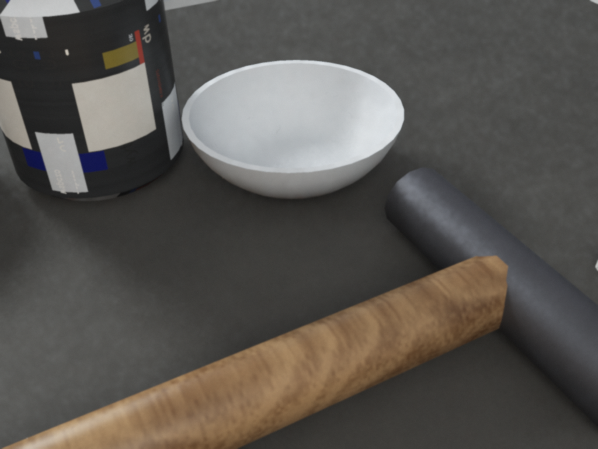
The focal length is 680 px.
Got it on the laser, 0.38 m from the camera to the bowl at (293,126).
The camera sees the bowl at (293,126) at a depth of 0.38 m.
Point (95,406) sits 0.245 m from the camera.
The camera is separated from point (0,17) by 0.276 m.
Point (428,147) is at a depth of 0.373 m.
